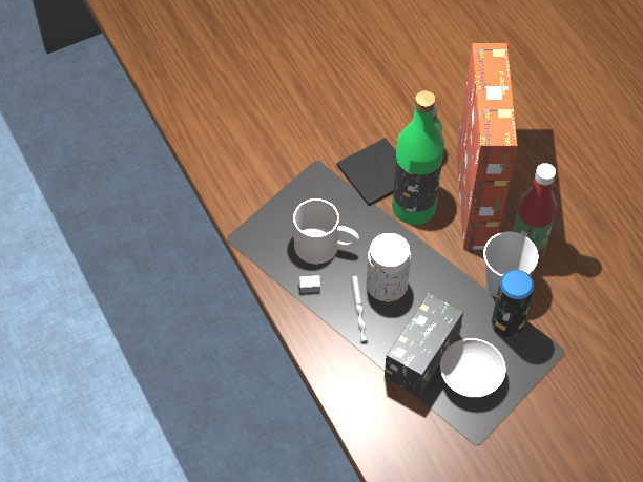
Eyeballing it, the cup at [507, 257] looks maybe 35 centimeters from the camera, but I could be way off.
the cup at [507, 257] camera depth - 232 centimeters.
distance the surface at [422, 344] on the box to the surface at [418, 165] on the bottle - 29 centimeters.
